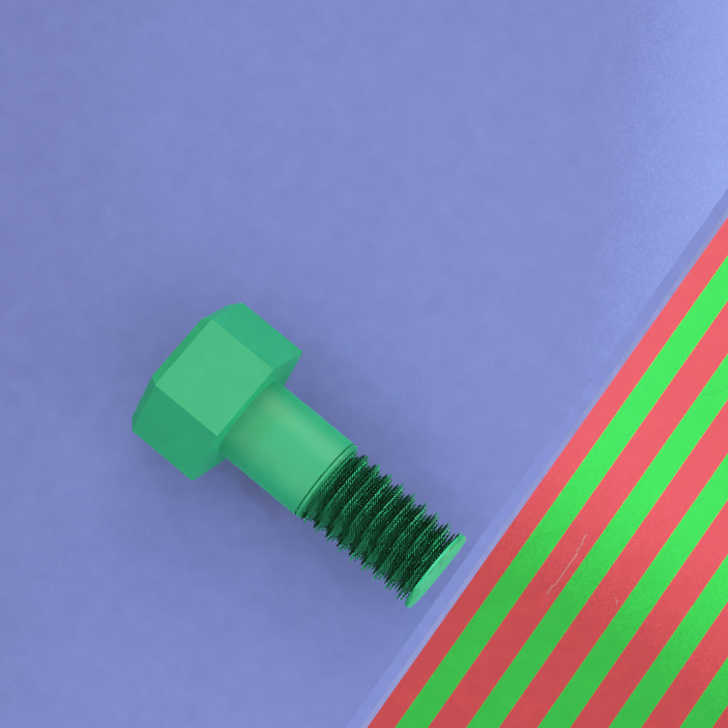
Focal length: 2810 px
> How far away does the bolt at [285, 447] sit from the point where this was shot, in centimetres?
46.5cm
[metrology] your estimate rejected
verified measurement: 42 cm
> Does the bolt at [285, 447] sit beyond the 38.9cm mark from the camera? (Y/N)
Y
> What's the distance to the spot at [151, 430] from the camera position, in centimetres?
42.4cm
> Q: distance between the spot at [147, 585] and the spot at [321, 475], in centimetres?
3.5cm
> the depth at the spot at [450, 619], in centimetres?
101.7cm
